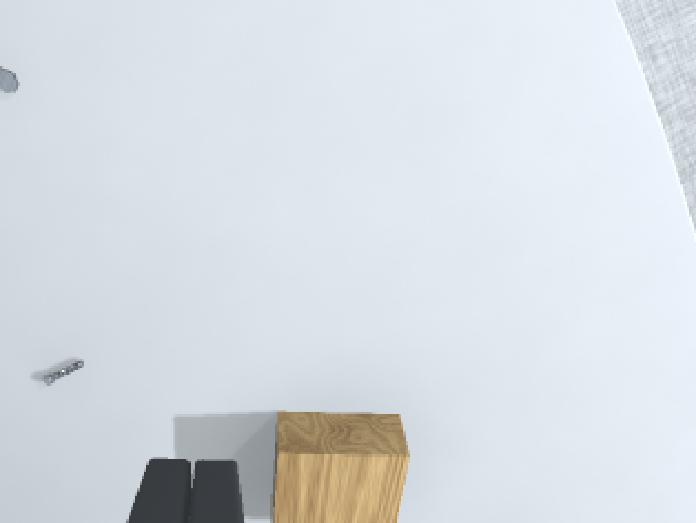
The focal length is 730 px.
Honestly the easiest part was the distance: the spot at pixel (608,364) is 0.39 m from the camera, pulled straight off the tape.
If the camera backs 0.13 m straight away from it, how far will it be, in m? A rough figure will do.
0.52
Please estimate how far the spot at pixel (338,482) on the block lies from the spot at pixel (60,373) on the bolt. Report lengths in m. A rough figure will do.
0.15
